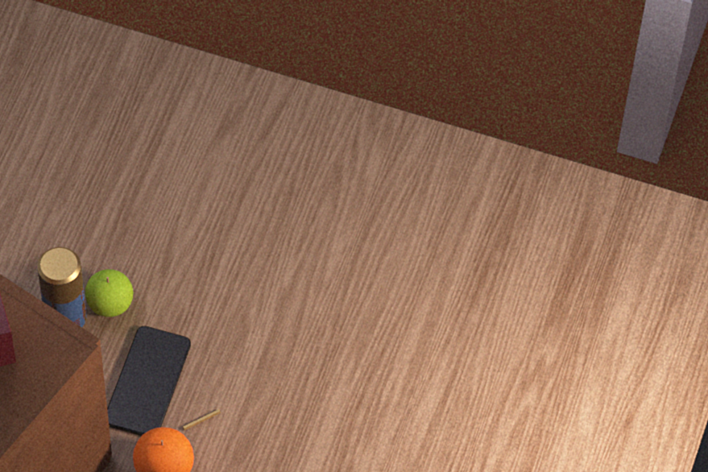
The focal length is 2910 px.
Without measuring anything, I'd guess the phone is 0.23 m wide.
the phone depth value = 3.59 m
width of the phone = 0.07 m
